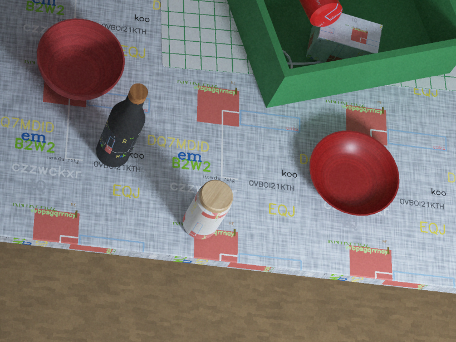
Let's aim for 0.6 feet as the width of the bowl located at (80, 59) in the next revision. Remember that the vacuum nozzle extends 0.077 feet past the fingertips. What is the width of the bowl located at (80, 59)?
0.5 feet.

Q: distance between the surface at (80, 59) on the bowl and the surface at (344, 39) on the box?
1.6 feet.

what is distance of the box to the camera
9.2 feet.

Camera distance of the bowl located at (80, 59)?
9.1 feet.

